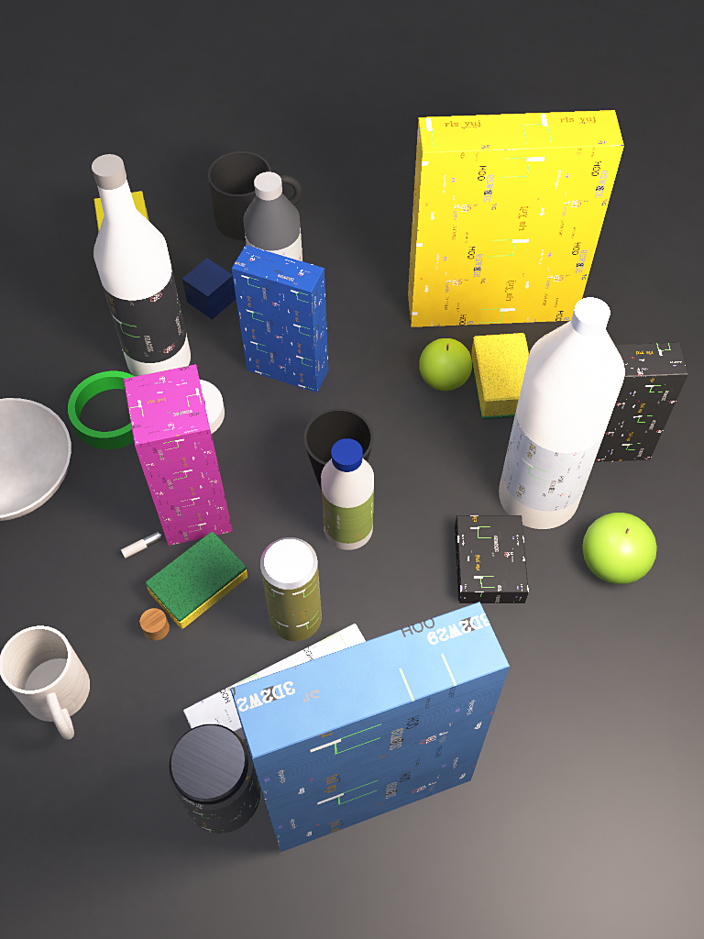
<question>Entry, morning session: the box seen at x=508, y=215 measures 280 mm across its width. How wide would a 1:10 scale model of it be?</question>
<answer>28 mm</answer>
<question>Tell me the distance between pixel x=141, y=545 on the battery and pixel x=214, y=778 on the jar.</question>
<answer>426 mm</answer>
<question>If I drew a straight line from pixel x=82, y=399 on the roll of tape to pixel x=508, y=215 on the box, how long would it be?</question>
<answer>711 mm</answer>
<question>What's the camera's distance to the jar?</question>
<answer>1217 mm</answer>
